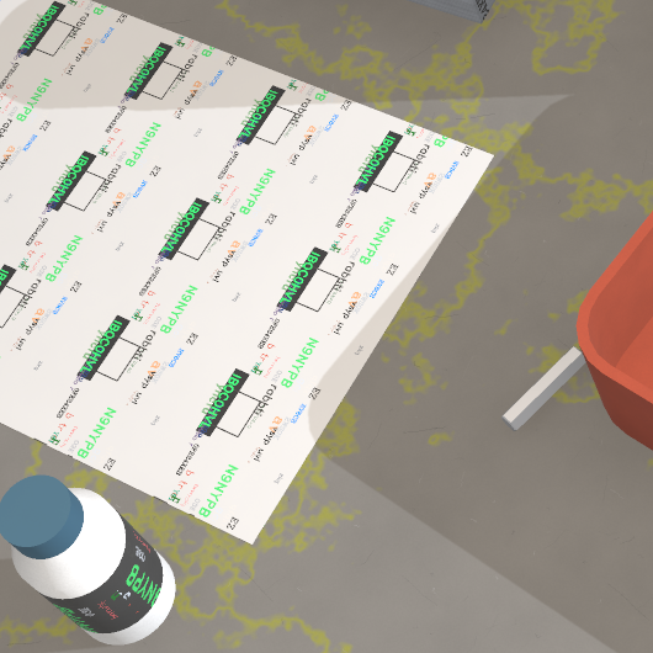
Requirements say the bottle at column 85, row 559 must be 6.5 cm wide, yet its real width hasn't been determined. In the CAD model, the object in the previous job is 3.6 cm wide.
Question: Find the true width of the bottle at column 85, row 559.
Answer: 4.3 cm

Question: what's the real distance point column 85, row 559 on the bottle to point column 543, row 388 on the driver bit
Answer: 20.1 cm

